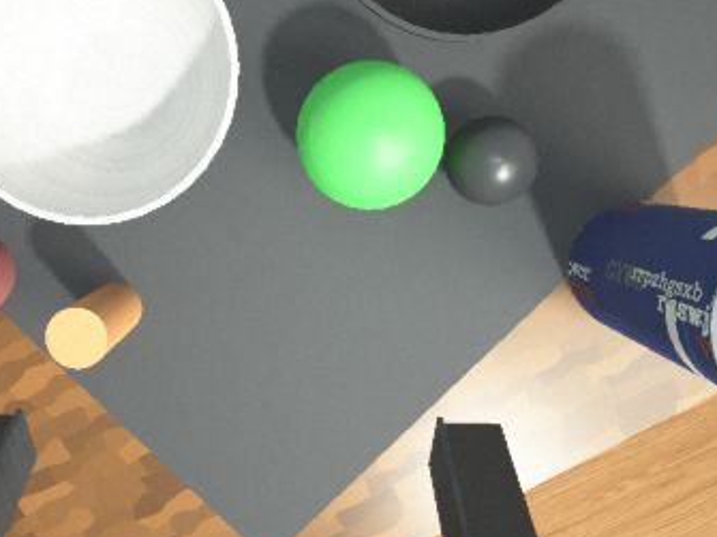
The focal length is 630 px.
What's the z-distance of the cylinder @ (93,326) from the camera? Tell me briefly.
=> Its depth is about 266 millimeters.
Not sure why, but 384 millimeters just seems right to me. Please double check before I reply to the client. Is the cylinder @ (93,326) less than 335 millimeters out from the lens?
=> Yes
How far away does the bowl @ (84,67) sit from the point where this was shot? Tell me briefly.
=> 298 millimeters or so.
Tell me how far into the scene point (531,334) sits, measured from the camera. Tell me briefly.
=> Looks like 344 millimeters.
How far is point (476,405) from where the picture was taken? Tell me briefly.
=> Close to 348 millimeters.
